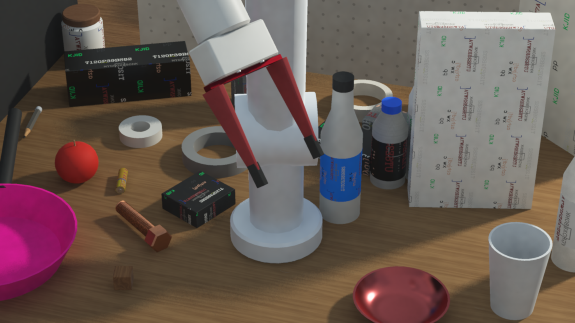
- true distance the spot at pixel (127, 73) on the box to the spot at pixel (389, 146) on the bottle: 0.49 metres
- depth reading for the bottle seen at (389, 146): 1.84 metres
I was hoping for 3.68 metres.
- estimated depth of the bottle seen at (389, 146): 1.84 metres
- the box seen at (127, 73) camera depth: 2.07 metres
